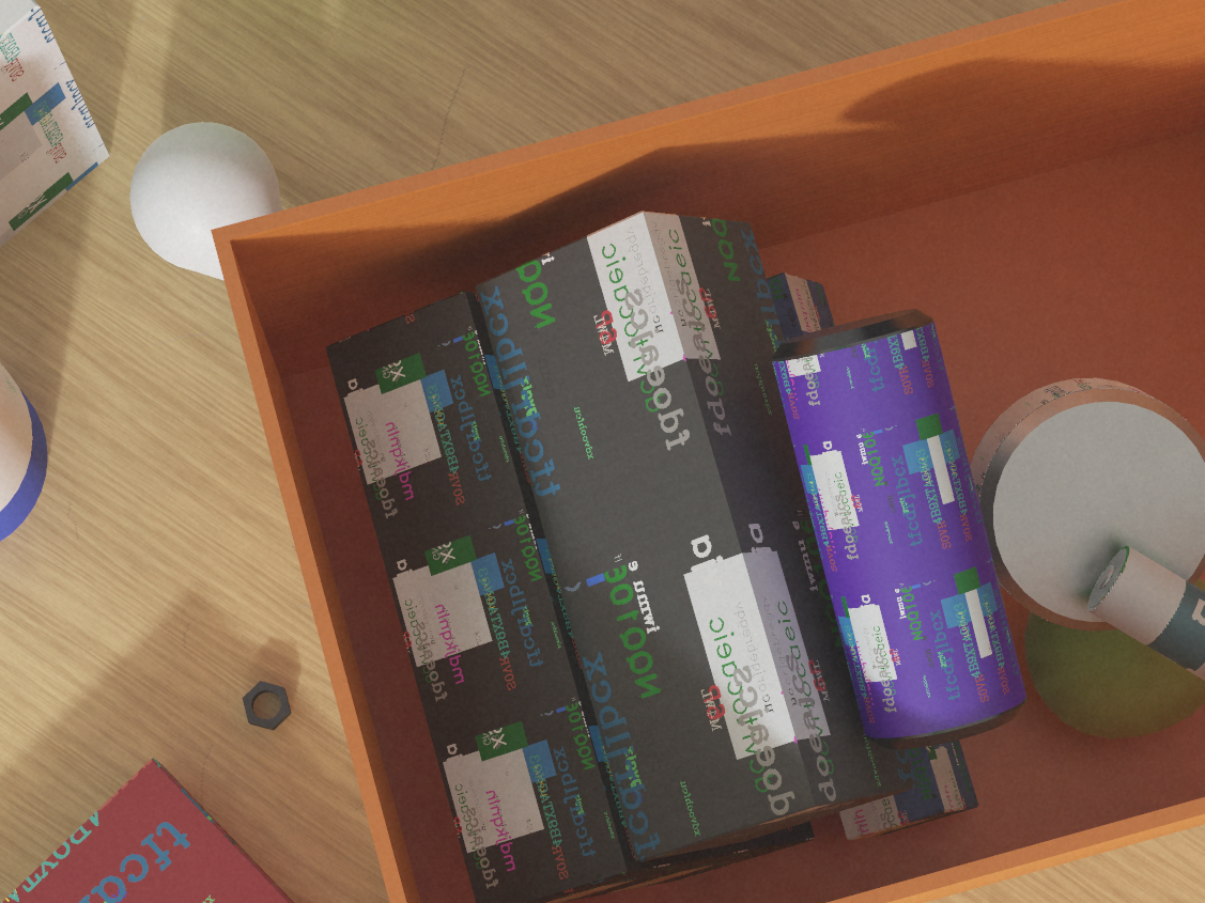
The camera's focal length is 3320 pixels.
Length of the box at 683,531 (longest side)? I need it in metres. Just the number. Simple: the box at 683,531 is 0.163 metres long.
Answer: 0.163
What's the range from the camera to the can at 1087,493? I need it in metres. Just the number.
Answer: 0.919
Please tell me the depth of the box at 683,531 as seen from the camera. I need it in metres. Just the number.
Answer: 0.86
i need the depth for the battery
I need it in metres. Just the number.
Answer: 0.902
